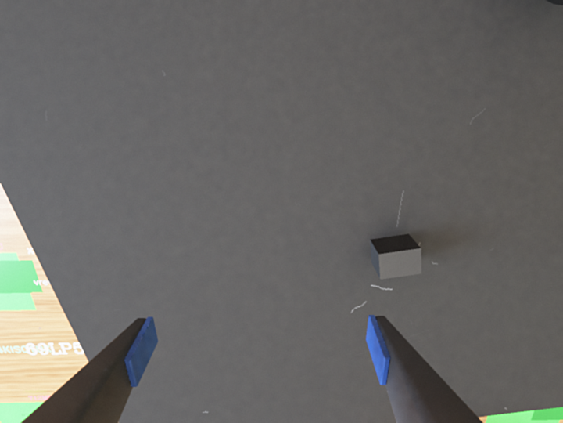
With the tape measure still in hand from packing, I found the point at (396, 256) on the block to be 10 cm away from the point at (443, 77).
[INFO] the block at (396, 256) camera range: 19 cm.
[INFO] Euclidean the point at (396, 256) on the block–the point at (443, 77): 10 cm.
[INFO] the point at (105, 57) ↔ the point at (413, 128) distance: 17 cm.
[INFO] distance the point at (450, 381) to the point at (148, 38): 31 cm.
